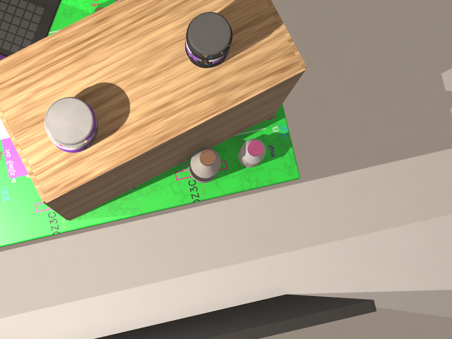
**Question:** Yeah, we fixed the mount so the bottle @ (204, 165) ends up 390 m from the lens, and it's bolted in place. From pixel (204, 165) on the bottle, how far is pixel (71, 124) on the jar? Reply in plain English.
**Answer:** Estimated: 0.48 m.

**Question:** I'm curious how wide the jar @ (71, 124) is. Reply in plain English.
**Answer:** 0.08 m

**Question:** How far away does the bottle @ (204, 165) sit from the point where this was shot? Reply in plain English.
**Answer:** 390 m can't be right. It looks like about 2.33 m.

